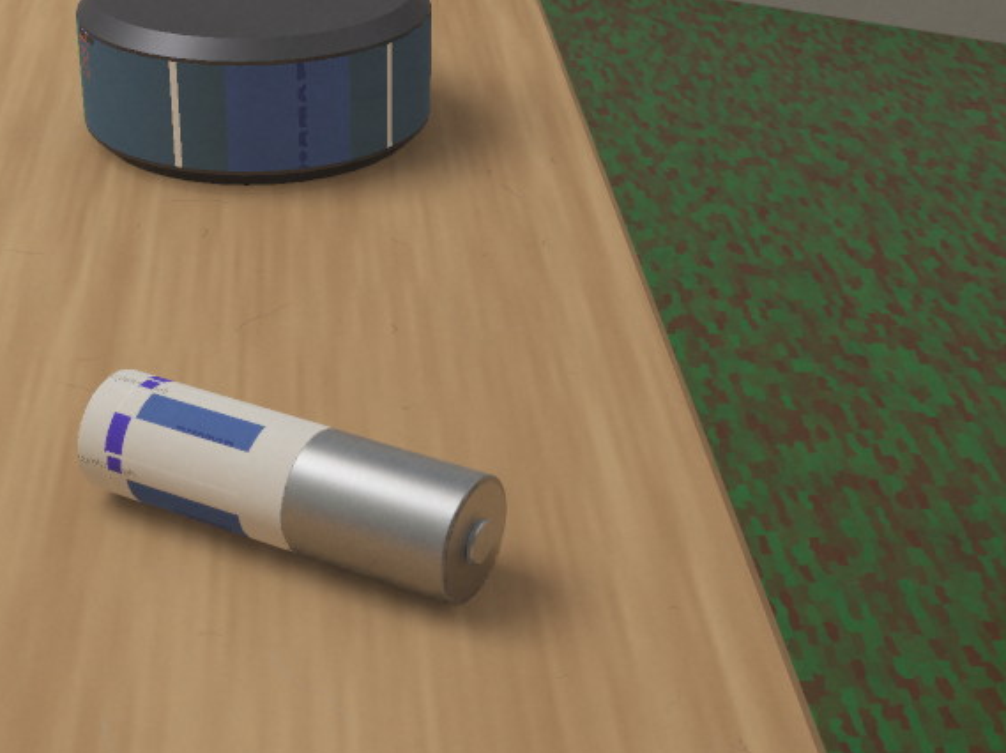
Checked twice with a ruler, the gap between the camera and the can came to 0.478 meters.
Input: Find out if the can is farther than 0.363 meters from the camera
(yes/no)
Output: yes
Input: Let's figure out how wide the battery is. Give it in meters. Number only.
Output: 0.022
